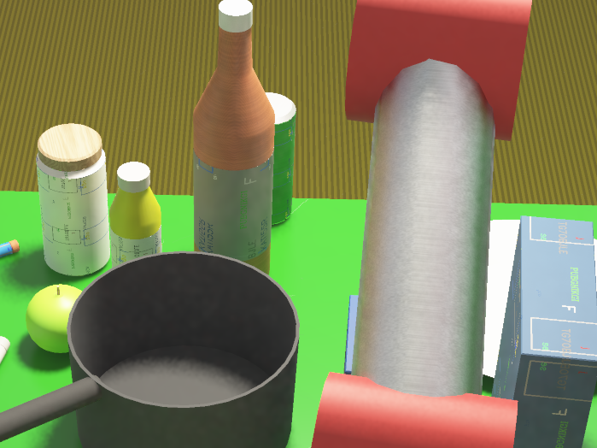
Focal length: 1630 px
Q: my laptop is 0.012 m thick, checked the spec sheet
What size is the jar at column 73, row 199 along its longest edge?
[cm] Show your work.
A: Depth ≈ 158.2 cm
Edges: (68, 124), (76, 276)
Apparent span = √((76 - 68)² + (276 - 124)²) = 152 px
Actual span = depth · apparent span / focal length = 158.2 · 152 / 1630 = 14.8 cm
